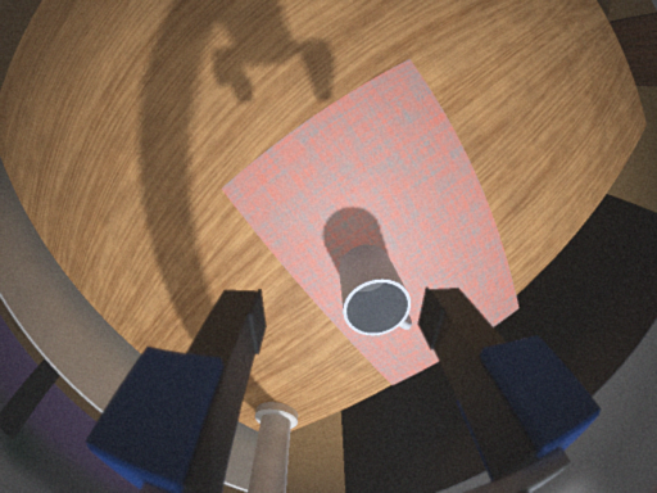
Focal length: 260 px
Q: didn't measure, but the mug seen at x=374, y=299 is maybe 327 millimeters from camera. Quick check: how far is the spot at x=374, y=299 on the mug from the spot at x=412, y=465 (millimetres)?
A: About 553 millimeters
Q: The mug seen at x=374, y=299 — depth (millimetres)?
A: About 319 millimeters
